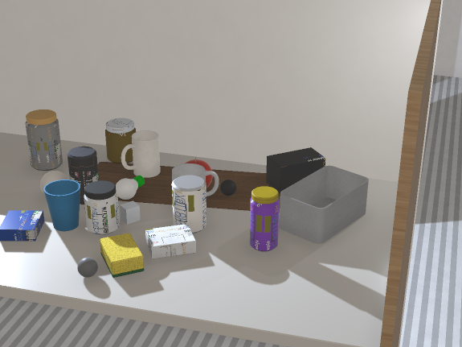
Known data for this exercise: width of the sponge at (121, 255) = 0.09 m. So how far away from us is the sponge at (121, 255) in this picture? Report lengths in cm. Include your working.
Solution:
True size: about 9.0 cm (given)
Edges: (103, 258), (139, 251)
Size in the image = sqrt((139 - 103)^2 + (258 - 251)^2) = 37 px
Focal length: about 780 px
Distance = focal length * true size / size in the image = 780 * 9.0 / 37 = 189.7 cm
